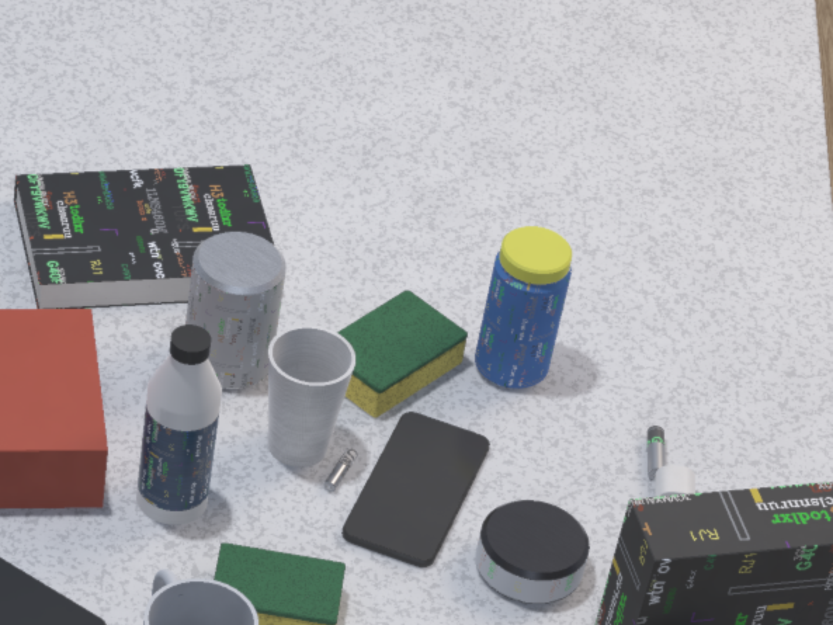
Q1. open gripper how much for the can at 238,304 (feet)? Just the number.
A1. 0.2

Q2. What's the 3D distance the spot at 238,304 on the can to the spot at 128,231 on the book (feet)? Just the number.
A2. 0.6

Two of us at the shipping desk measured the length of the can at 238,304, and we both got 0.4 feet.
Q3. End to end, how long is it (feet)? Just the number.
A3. 0.4

